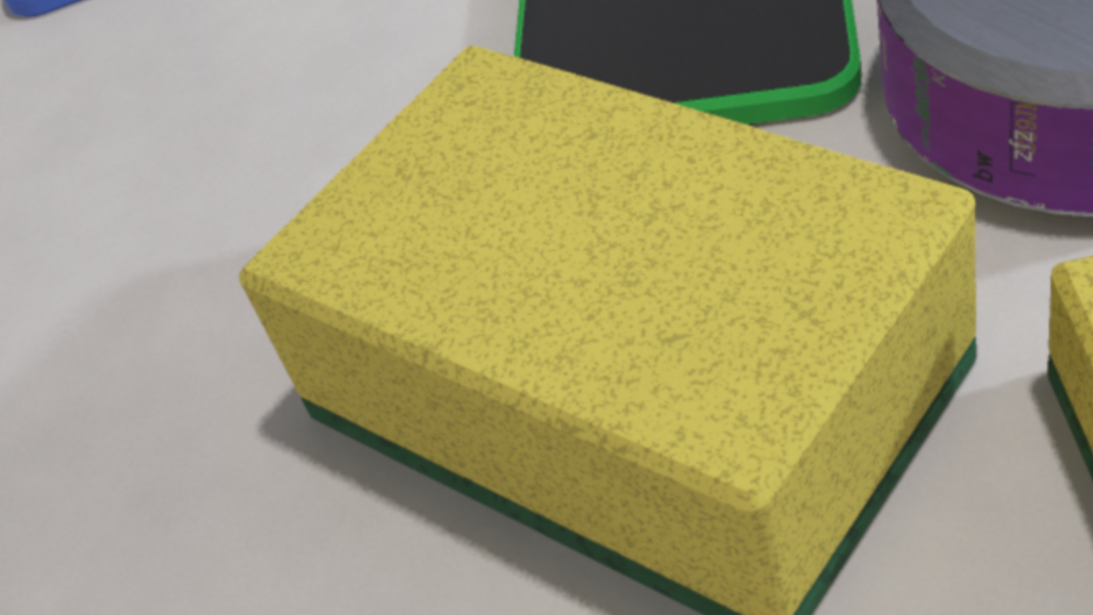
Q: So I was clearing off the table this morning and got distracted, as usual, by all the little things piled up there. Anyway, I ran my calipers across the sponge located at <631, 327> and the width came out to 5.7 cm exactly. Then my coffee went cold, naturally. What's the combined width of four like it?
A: 22.8 cm
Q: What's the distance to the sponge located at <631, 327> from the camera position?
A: 17.2 cm
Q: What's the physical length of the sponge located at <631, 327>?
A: 8.3 cm
